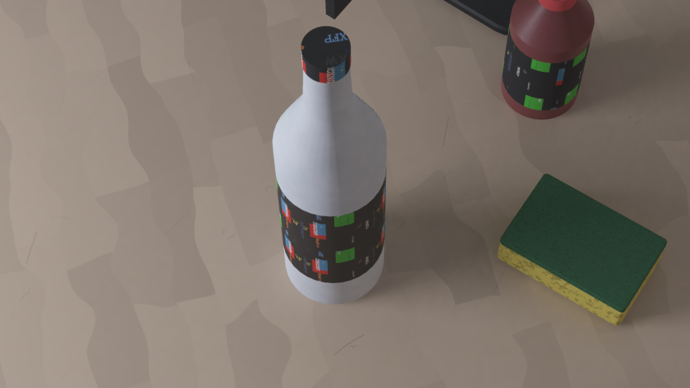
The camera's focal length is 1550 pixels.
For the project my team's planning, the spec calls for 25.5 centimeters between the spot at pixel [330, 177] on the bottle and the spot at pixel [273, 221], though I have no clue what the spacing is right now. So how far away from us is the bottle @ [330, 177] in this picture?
100.6 centimeters
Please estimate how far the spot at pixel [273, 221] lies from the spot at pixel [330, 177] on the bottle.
21.3 centimeters
